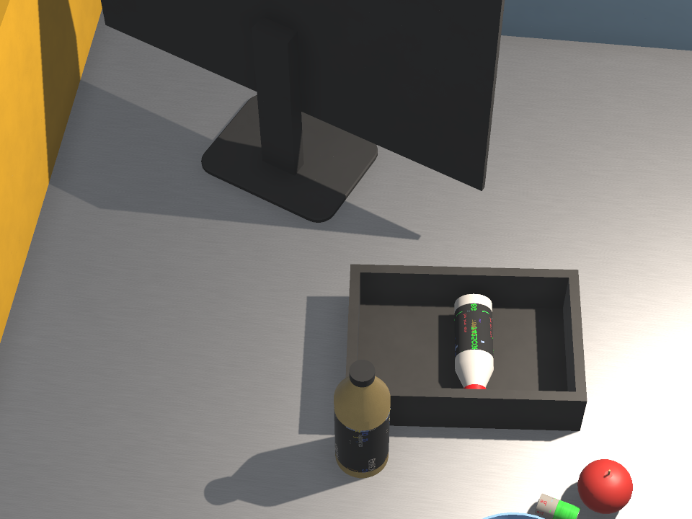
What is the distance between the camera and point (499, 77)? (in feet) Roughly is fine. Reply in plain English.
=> Measured from the camera, point (499, 77) is 7 ft away.
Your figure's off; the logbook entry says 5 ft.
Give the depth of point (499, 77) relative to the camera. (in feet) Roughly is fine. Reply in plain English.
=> Measured from the camera, point (499, 77) is 5 ft away.
